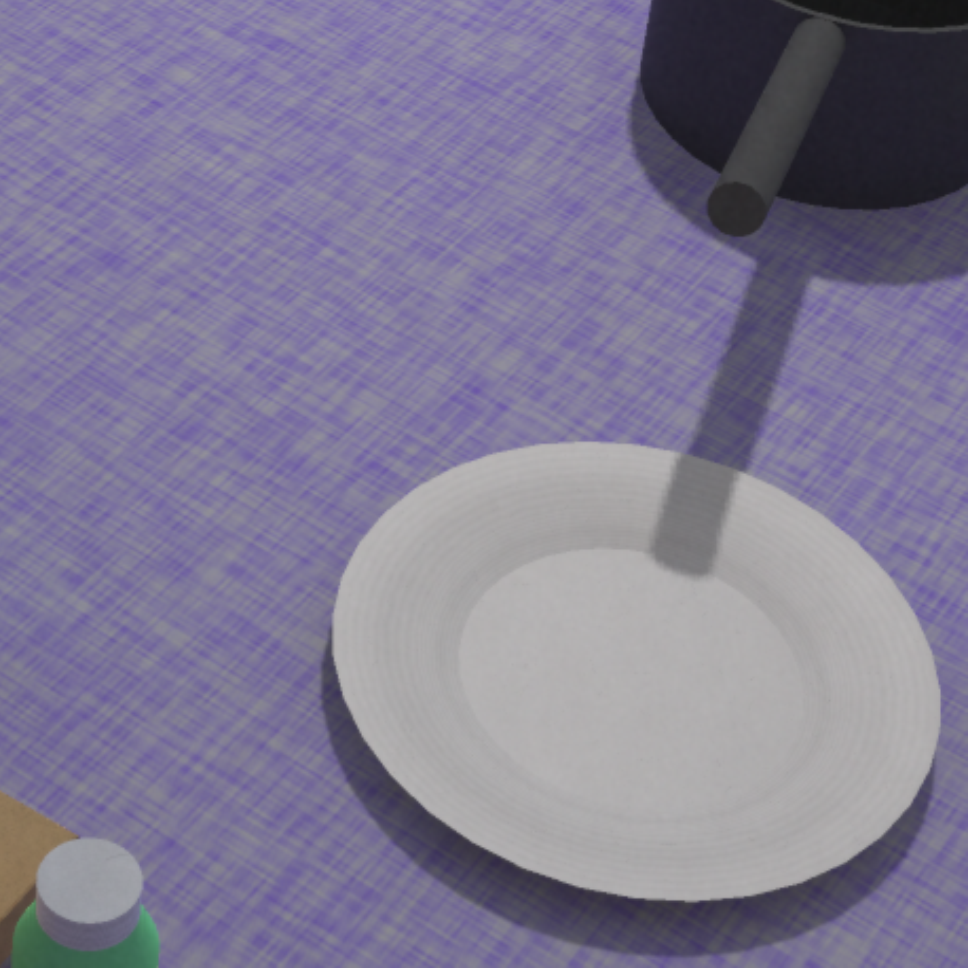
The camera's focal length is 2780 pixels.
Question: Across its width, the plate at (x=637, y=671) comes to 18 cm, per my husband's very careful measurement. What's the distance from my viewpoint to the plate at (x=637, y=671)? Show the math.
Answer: True size = 18.0 cm (given)
Opposite edges: (340, 582), (931, 760)
Size in pixels = √((931 − 340)² + (760 − 582)²) = 617 px
Distance = focal length × true size ÷ size in pixels = 2780 × 18.0 ÷ 617 = 81.1 cm
